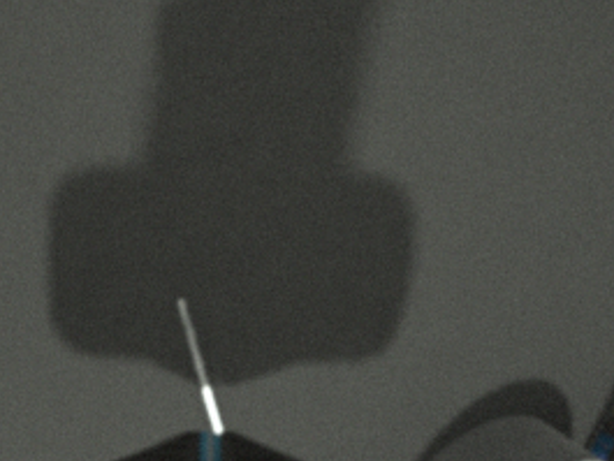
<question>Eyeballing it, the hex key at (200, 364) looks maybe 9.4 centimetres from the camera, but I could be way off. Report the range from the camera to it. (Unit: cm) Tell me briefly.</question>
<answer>Approximately 12.8 centimeters.</answer>
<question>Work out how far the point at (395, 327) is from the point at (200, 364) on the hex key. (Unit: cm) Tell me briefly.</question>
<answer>roughly 7.2 centimeters</answer>
